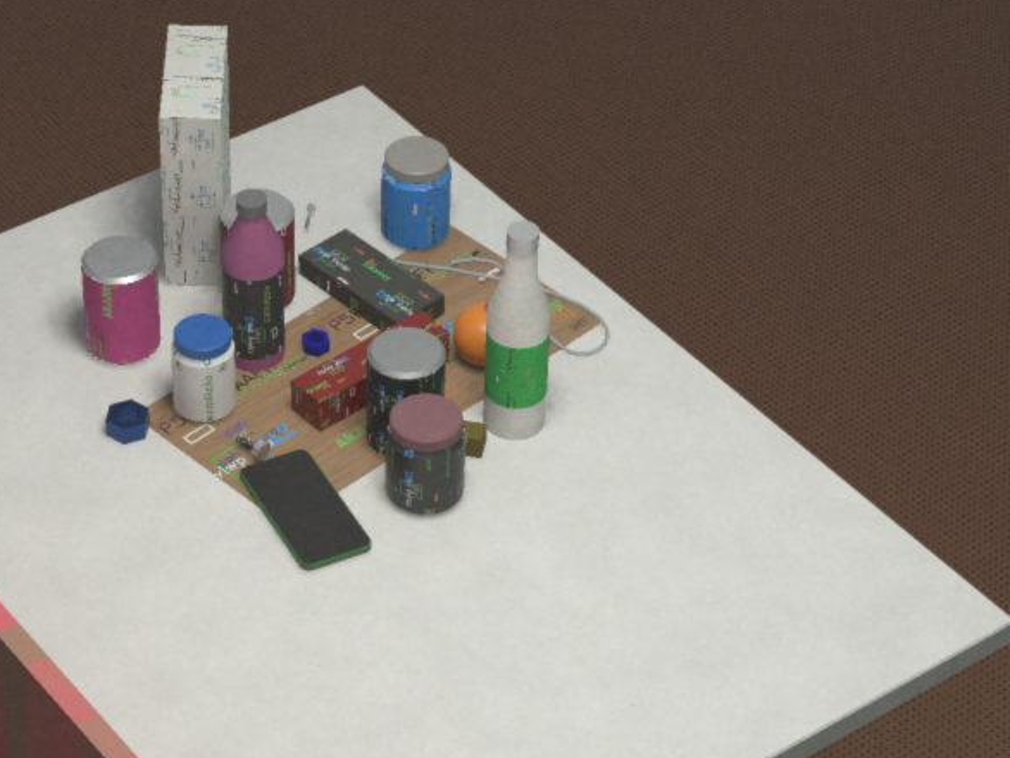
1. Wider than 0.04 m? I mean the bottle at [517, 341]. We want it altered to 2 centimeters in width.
yes
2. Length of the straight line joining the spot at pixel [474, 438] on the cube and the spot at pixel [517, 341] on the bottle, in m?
approx. 0.11 m
